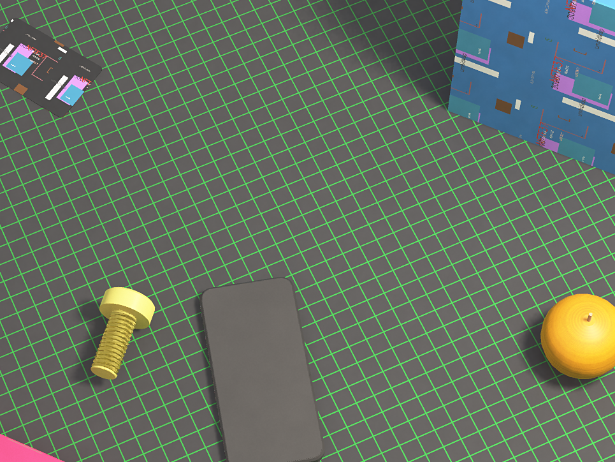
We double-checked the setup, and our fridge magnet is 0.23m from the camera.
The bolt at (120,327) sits 1.4m from the camera.
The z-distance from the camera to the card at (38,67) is 1.53m.
